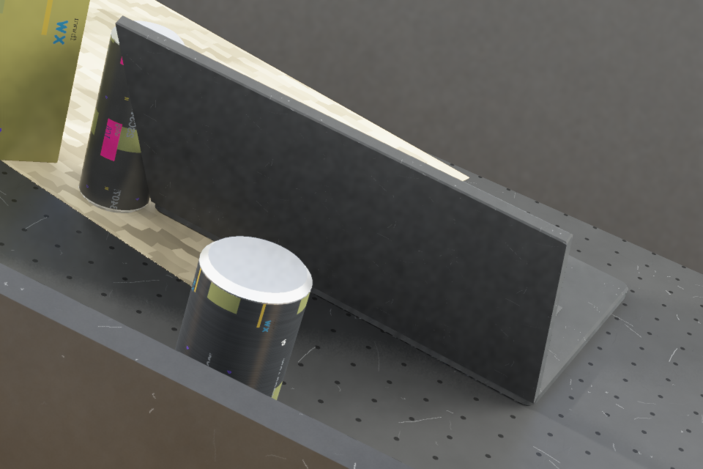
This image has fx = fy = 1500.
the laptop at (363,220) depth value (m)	0.962
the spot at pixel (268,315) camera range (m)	0.831
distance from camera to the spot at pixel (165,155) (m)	1.048
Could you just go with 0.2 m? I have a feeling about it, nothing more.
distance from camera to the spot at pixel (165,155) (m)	1.048
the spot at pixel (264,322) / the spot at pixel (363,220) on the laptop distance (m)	0.152
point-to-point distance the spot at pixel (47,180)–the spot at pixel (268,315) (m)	0.345
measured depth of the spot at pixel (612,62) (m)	1.592
